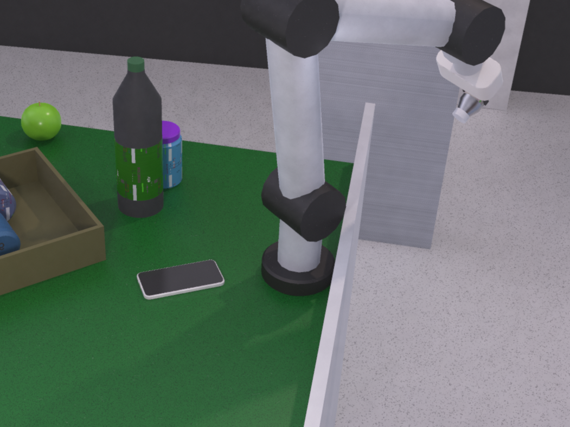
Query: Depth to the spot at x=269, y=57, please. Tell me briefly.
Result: The z-distance from the camera to the spot at x=269, y=57 is 1.46m.
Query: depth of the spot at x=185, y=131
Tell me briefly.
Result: Seen from the camera, the spot at x=185, y=131 lies at a depth of 3.7m.
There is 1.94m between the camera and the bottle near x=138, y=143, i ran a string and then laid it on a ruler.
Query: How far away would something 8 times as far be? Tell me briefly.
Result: It works out to 15.52m.
